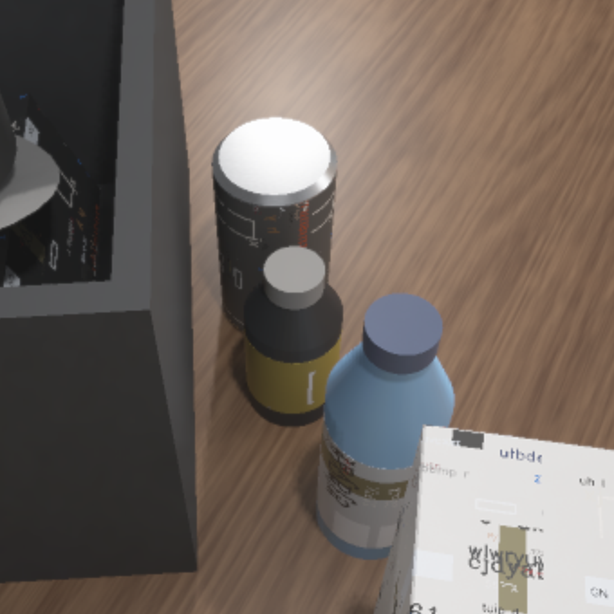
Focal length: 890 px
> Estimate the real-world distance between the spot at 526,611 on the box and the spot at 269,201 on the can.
256 mm
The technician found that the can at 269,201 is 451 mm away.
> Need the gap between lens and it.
451 mm
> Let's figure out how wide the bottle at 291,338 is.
49 mm
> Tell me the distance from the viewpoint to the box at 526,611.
252 mm
